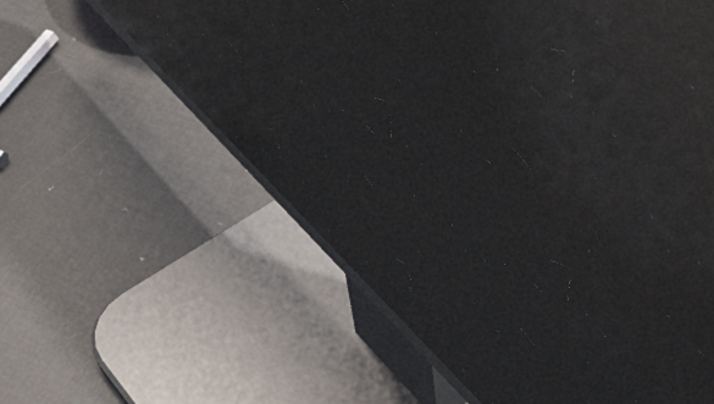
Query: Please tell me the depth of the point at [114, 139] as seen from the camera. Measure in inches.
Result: 28 inches or so.
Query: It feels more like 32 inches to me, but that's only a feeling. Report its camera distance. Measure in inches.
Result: Approximately 28 inches.
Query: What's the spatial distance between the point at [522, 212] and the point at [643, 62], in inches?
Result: Approximately 4 inches.
